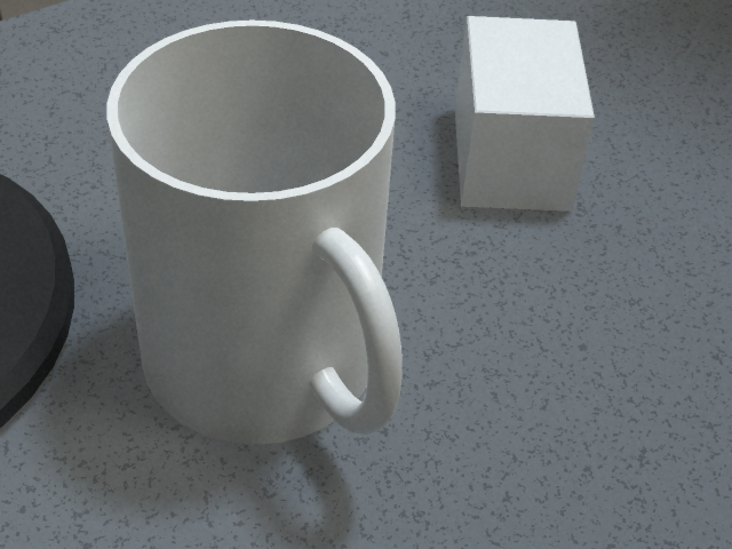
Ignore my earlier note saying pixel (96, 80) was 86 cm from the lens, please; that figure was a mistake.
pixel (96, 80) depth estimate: 52.3 cm
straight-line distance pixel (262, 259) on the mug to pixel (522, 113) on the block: 15.4 cm
